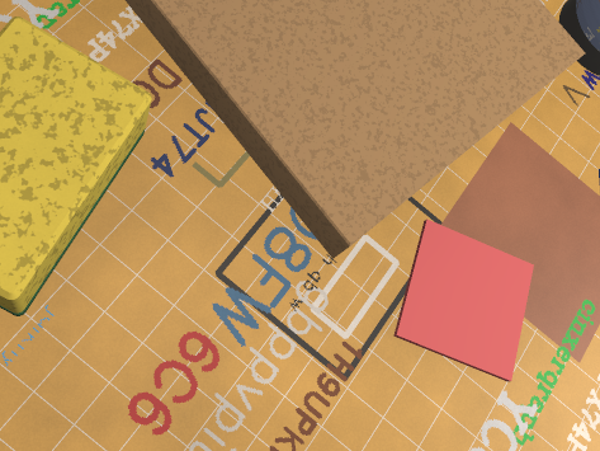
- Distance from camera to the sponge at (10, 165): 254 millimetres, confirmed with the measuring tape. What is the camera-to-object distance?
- 254 millimetres
